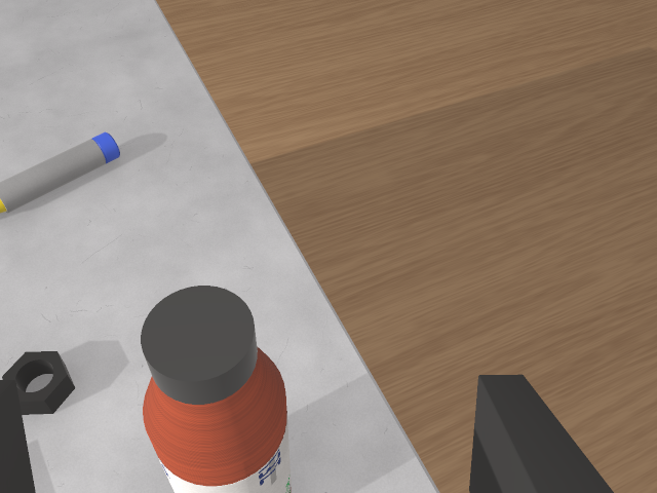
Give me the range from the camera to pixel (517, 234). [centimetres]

135.1 centimetres.

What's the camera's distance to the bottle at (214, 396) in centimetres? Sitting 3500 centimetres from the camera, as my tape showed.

That 3500 centimetres doesn't fit this picture. I'd estimate 16.5 centimetres.

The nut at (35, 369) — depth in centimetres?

29.8 centimetres.

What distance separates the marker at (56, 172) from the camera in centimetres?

37.3 centimetres.

